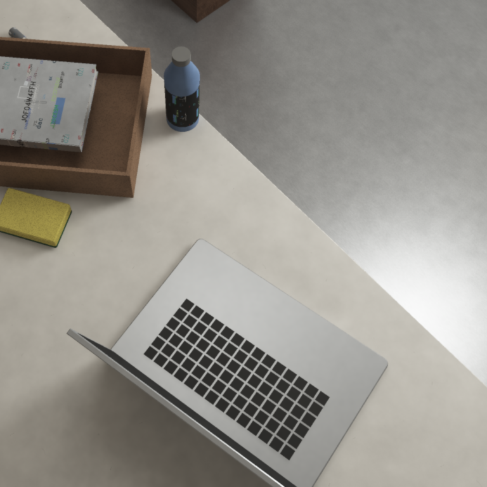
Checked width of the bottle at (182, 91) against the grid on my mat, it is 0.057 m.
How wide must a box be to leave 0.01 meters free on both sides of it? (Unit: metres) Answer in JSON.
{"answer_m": 0.077}
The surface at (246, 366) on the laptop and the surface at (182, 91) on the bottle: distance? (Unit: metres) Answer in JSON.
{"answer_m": 0.448}
